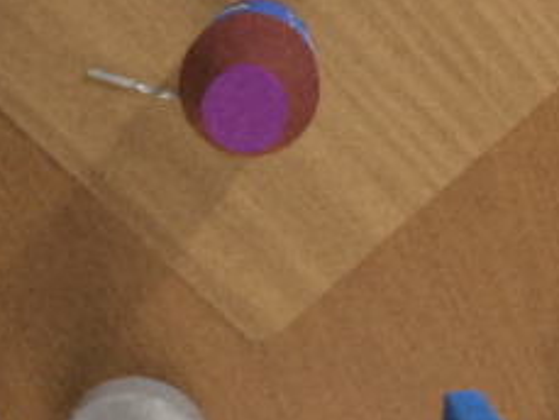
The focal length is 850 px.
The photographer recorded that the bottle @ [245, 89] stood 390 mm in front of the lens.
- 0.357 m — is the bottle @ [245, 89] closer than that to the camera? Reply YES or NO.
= NO
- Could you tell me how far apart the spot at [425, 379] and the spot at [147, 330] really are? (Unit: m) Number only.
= 0.224
